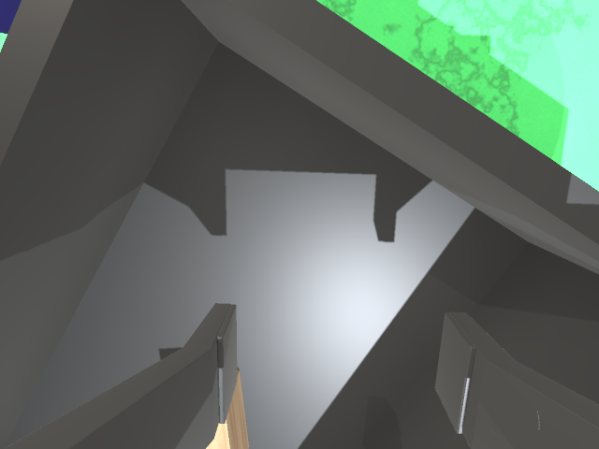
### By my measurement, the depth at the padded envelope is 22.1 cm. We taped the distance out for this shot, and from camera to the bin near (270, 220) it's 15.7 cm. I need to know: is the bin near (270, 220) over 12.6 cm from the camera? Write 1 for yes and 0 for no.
1

